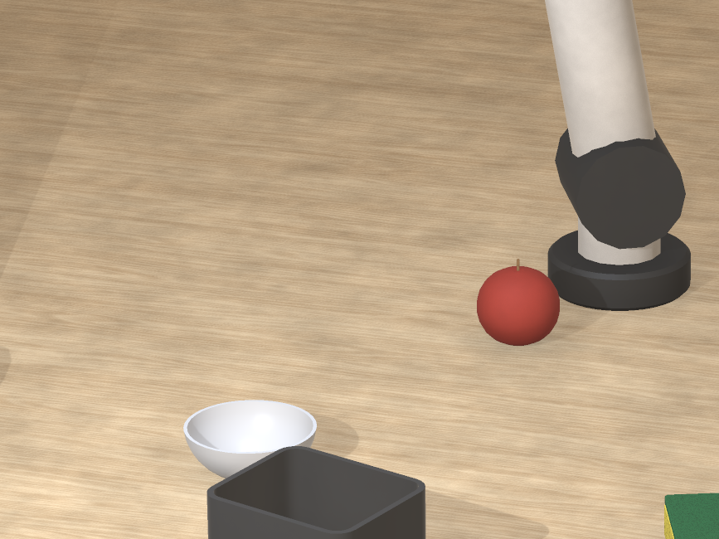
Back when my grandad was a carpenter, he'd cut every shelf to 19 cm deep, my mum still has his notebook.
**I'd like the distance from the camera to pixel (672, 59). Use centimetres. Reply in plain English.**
491 cm from the camera.

